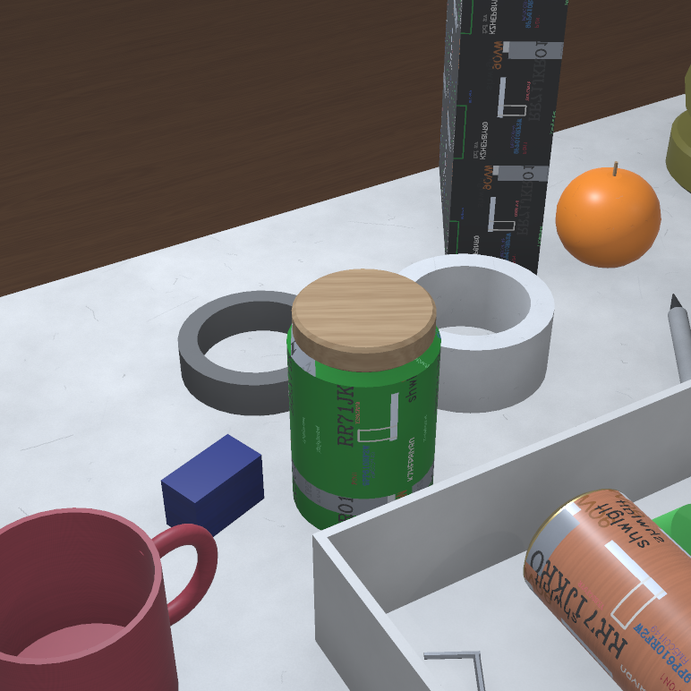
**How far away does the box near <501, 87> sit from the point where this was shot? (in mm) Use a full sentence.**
Relative to the camera, the box near <501, 87> sits at a depth of 762 mm.

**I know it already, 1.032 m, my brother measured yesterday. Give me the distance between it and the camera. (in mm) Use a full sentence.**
Along the camera's viewing axis, the box near <501, 87> is 1032 mm out.

